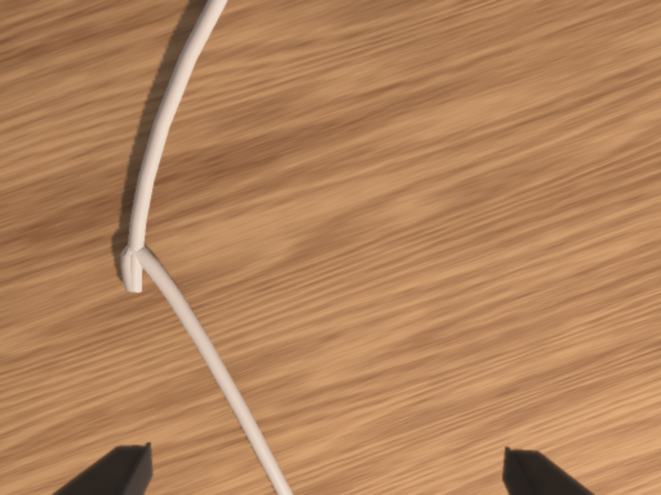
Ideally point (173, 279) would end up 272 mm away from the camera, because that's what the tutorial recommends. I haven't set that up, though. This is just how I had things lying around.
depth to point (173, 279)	228 mm
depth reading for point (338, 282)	234 mm
